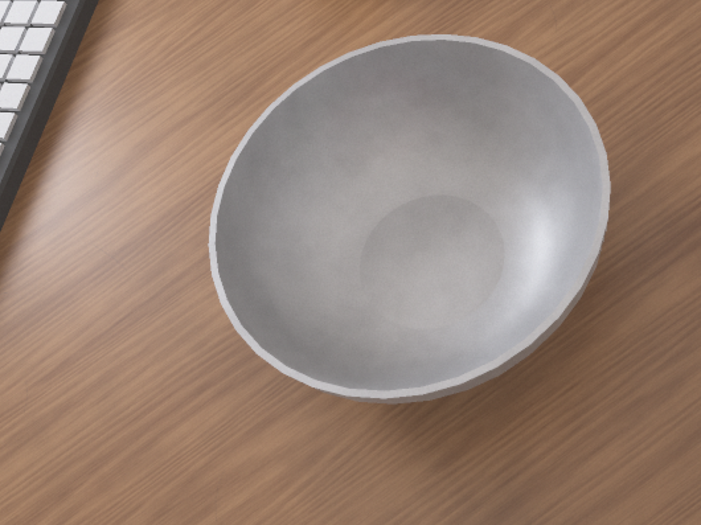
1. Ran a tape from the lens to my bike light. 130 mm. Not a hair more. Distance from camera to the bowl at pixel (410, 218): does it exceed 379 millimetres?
yes
